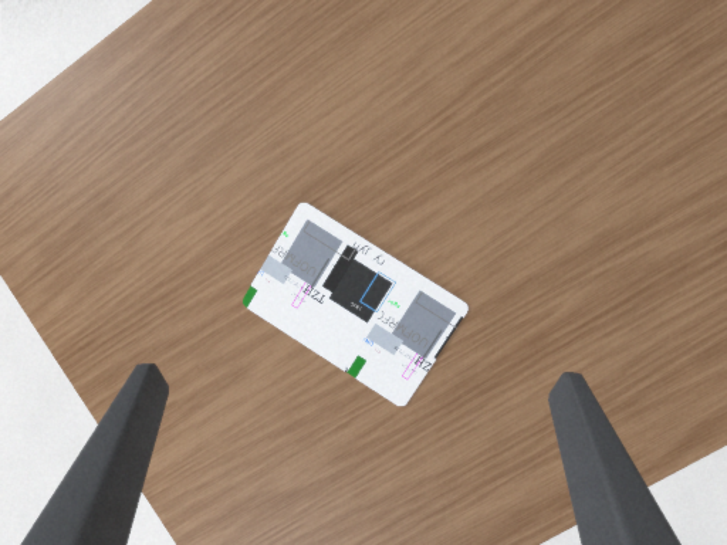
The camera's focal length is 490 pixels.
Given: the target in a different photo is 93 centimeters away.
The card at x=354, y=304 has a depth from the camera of 21.3 centimeters.
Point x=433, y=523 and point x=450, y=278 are 10.9 centimeters apart.
